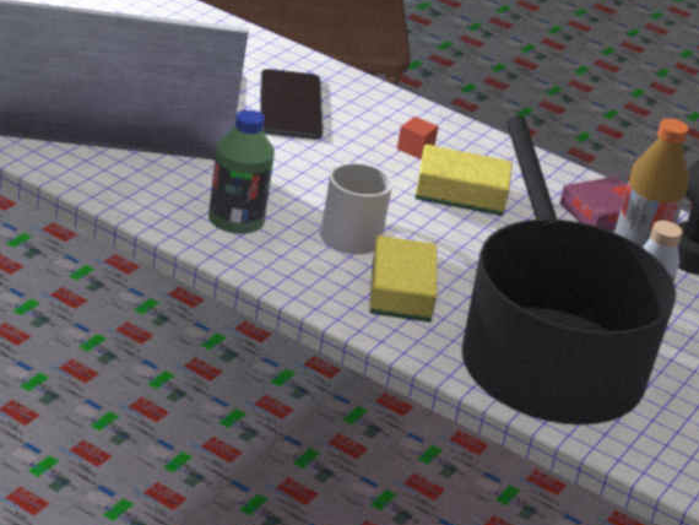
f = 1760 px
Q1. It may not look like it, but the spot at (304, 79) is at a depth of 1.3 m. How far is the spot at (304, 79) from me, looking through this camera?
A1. From what you told me, 1.3 m.

